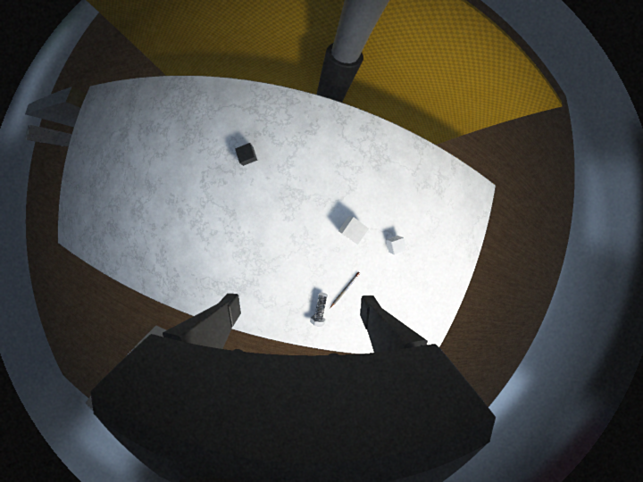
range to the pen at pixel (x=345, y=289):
0.46m.
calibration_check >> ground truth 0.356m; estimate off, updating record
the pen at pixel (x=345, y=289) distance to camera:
0.356m.
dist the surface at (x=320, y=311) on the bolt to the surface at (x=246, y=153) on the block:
0.277m.
